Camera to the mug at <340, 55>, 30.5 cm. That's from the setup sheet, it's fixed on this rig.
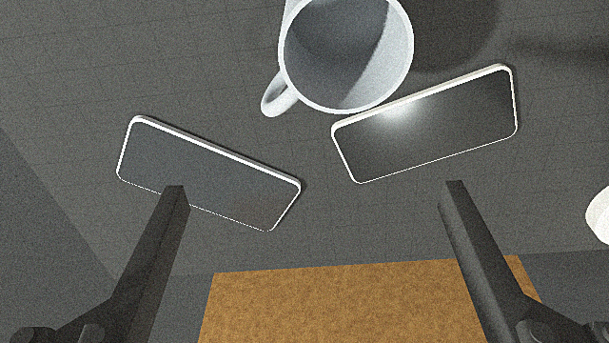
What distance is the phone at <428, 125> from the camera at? Depth: 34 cm.
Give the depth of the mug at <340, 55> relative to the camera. I'll go with the given 30.5 cm.
